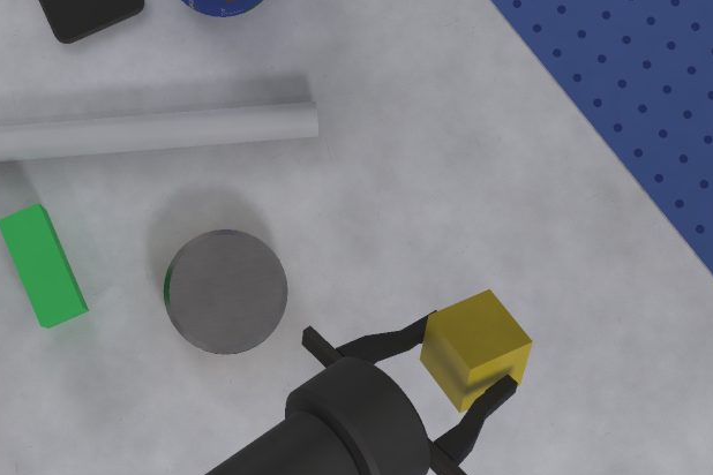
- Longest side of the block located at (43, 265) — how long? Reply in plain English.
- The true length of the block located at (43, 265), not its pixel size, is 0.08 m.
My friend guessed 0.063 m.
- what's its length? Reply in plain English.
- Along its longest axis, the block located at (43, 265) measures 0.08 m.
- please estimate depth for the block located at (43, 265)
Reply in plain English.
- The distance between the lens and the block located at (43, 265) is 1.085 m.
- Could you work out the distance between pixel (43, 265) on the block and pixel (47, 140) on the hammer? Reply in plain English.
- Between pixel (43, 265) on the block and pixel (47, 140) on the hammer, the distance is 0.092 m.
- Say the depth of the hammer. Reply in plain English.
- The hammer is at a depth of 1.119 m.
